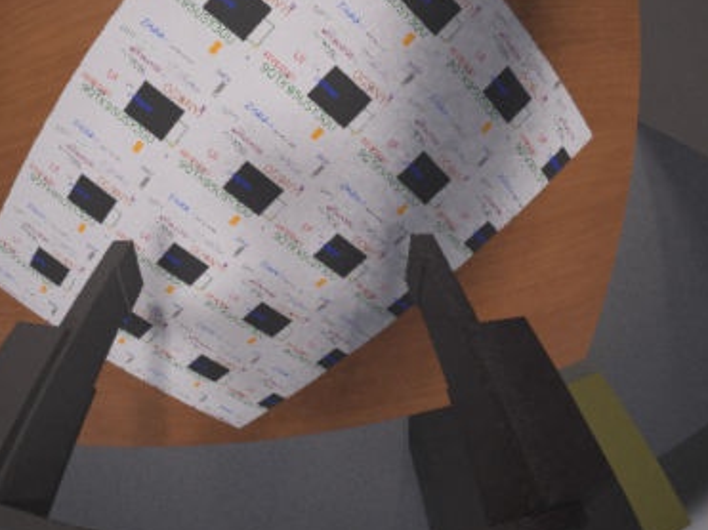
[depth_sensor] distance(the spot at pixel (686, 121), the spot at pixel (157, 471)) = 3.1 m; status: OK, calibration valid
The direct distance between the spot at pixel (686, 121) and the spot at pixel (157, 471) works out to 3.1 m.
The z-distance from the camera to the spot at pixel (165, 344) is 0.259 m.
